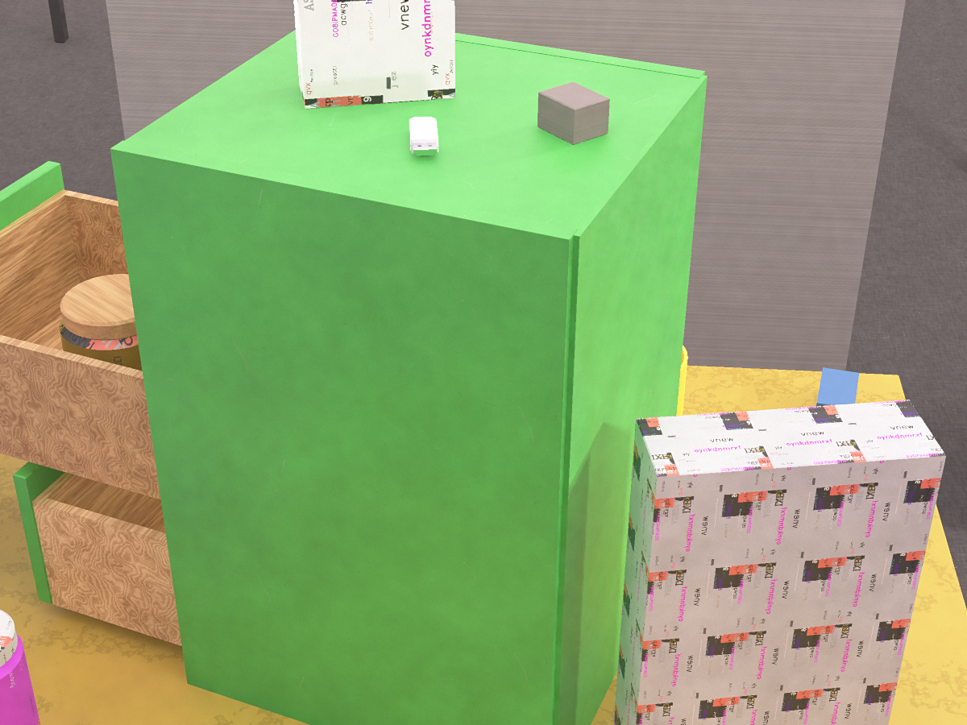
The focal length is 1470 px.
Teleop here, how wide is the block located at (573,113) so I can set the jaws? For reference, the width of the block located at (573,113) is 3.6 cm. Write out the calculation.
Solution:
Actual size = 3.6 cm (given)
There's nothing to calculate: the width is 3.6 cm.
